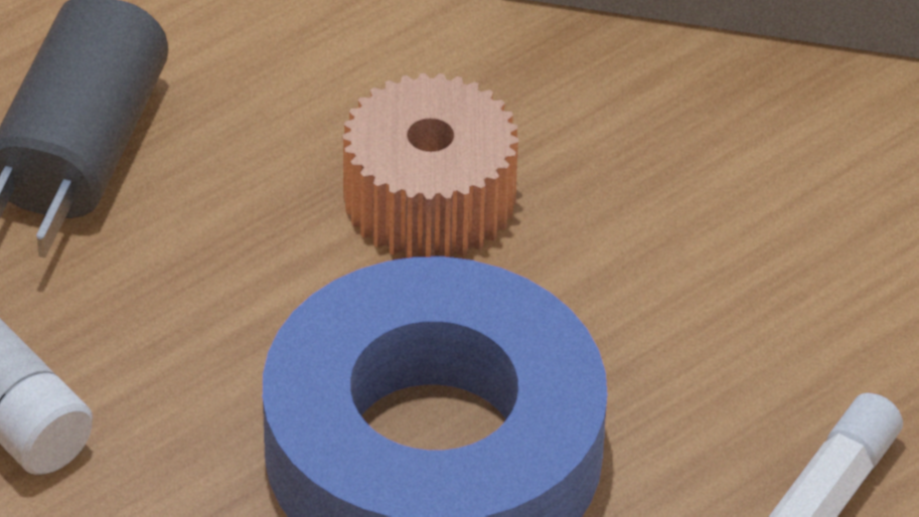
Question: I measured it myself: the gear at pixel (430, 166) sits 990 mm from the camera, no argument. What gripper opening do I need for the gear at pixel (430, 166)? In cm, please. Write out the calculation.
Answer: Distance from the camera = 99.0 cm (as stated)
Edge pixels: (343, 165), (516, 165)
Apparent size = 516 - 343 = 173 px
Focal length ~ 3580 px
Real size = distance from the camera * apparent size / focal length = 99.0 * 173 / 3580 = 4.8 cm
